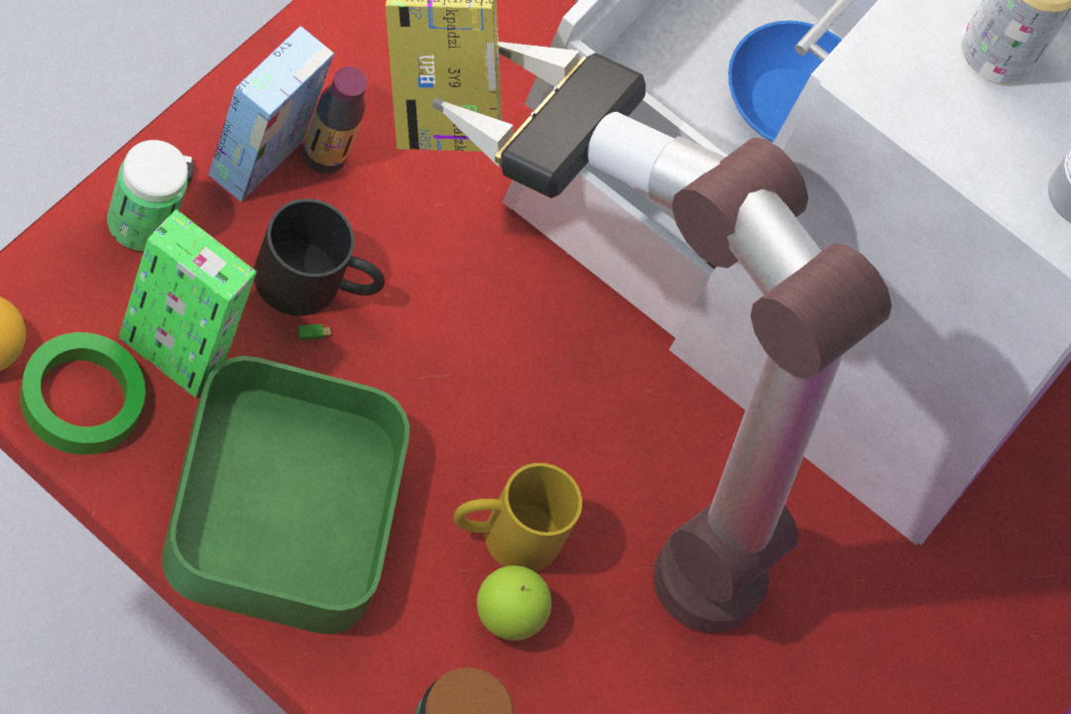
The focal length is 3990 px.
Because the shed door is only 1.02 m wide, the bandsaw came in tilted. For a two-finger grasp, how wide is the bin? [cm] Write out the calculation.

Depth ≈ 343.9 cm
Endpoints: (181, 470), (390, 520)
Apparent size = √((390 - 181)² + (520 - 470)²) = 215 px
Physical size = depth × apparent size / focal length = 343.9 × 215 / 3990 = 18.5 cm
